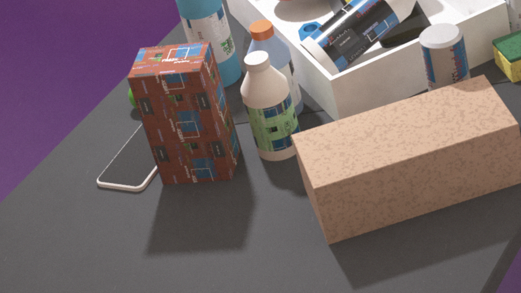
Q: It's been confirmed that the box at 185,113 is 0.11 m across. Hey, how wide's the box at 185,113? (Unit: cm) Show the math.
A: True size = 11.0 cm (your figure)
No estimate is needed, so the answer is 11.0 cm.
